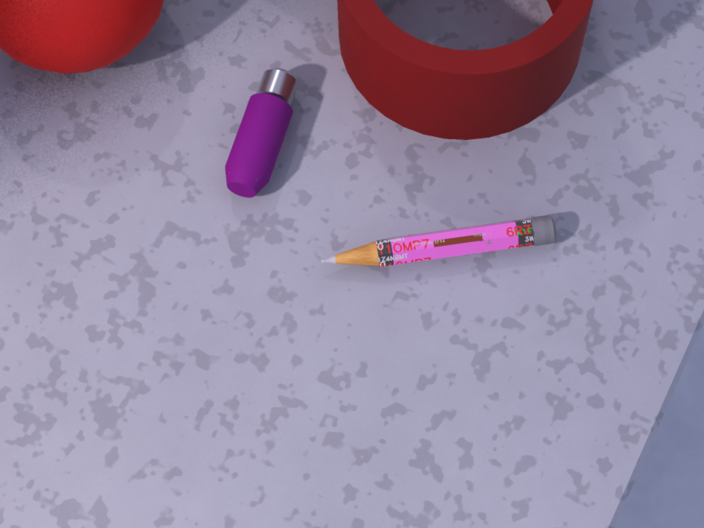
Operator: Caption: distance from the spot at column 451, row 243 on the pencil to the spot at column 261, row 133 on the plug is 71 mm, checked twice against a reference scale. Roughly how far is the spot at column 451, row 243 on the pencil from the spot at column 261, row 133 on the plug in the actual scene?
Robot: 71 mm.
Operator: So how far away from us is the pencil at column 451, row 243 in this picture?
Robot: Around 463 mm.
